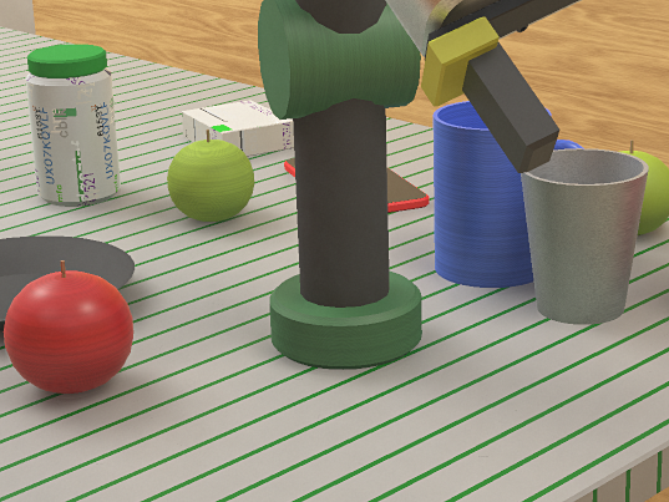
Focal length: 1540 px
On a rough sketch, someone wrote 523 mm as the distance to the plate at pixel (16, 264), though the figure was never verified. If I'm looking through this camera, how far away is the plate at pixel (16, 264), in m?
~1.135 m.
